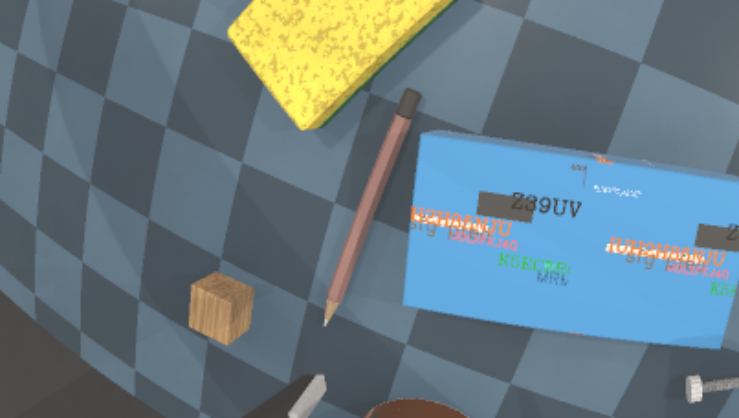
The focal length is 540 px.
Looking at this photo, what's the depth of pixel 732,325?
0.223 m
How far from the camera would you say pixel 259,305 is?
0.308 m
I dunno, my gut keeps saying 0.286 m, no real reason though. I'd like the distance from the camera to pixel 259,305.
0.308 m
